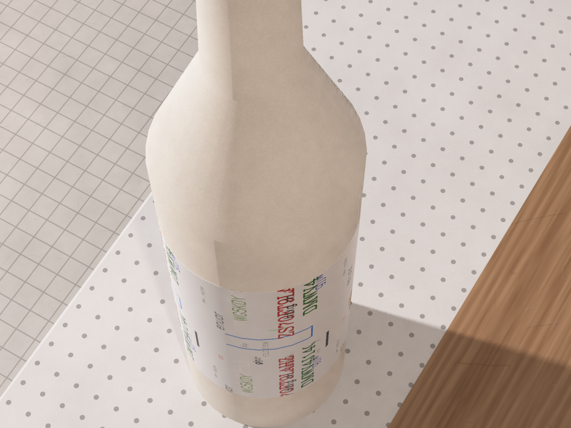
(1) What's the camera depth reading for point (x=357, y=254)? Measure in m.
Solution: 0.581
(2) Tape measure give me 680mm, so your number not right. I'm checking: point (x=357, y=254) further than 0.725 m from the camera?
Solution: nope
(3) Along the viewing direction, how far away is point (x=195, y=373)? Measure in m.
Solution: 0.613
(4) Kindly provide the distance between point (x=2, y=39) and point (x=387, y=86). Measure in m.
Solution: 1.291
